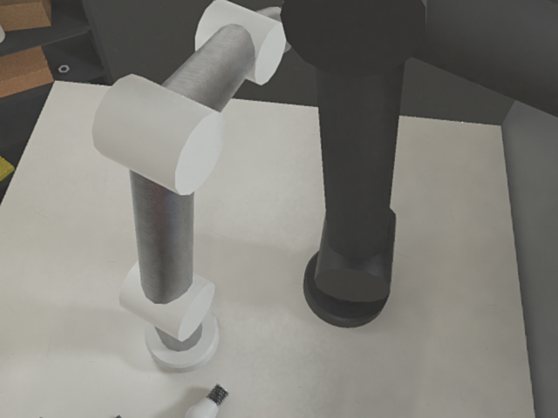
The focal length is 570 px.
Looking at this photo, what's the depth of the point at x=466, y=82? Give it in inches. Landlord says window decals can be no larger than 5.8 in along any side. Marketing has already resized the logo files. 79.5 in
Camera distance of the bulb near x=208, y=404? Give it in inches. 31.4 in
